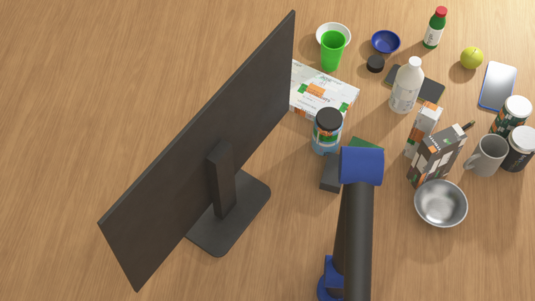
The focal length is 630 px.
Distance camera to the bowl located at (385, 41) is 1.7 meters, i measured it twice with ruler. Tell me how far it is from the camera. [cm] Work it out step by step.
Depth = 170.0 cm (as stated)
No estimate is needed, so the answer is 170.0 cm.
